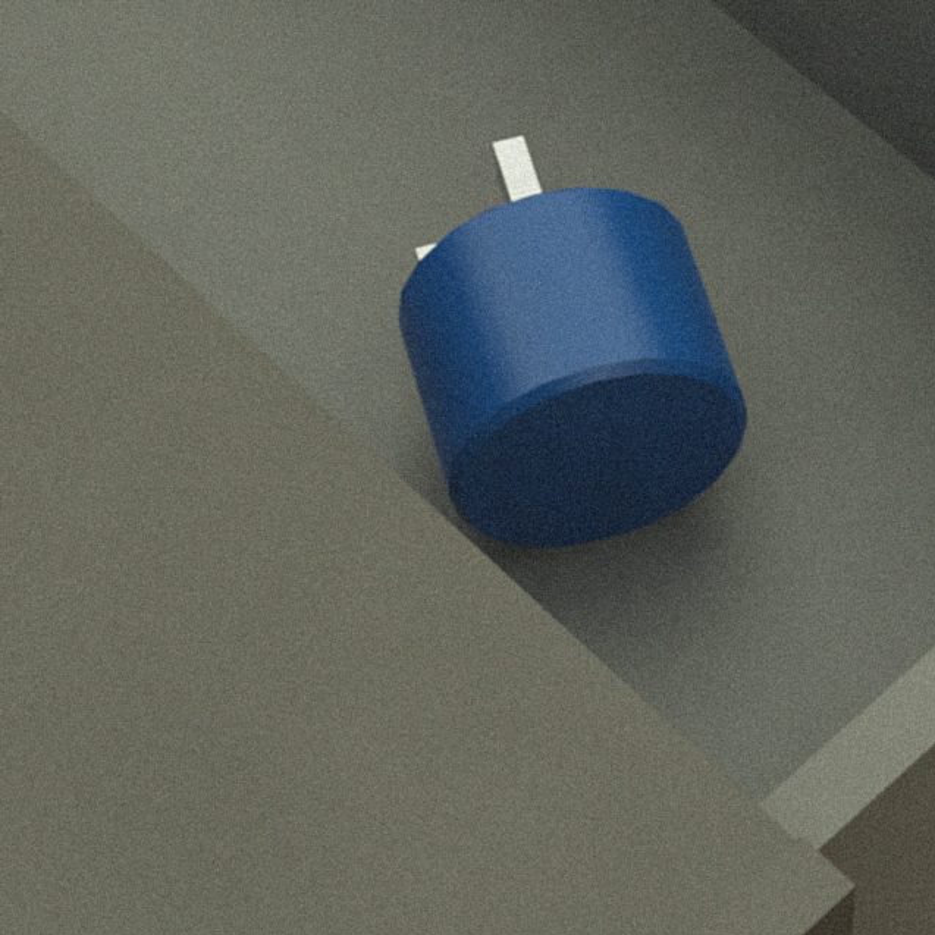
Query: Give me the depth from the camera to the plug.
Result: 396 mm
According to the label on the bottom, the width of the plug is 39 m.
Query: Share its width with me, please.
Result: Roughly 39 mm. The 39 m figure must have the wrong number or unit.
